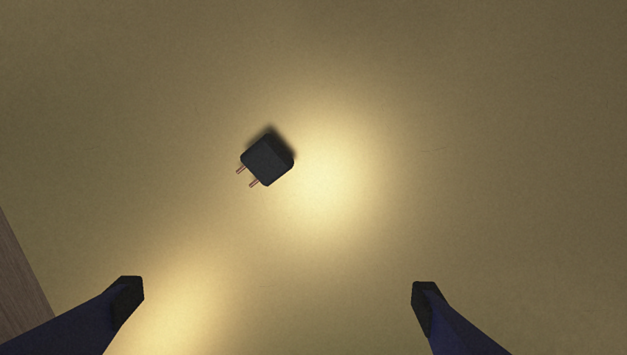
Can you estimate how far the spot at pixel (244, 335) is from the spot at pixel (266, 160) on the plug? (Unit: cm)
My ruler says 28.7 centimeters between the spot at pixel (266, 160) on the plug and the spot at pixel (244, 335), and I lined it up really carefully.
28.7 centimeters

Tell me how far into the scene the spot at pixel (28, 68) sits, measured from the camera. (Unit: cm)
36.7 centimeters

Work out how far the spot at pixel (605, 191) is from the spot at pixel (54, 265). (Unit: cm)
67.6 centimeters

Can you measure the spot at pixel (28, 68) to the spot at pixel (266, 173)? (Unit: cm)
27.9 centimeters

